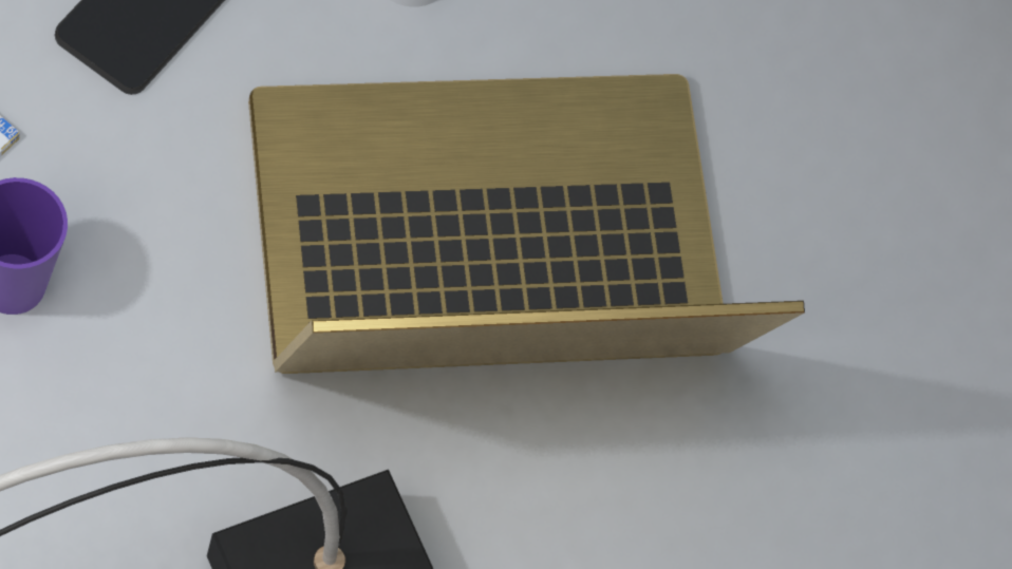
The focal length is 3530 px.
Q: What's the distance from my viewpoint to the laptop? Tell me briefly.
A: Approximately 2.42 metres.
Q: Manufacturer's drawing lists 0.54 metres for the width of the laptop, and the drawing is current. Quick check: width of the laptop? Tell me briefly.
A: Using the given value, 0.54 metres.
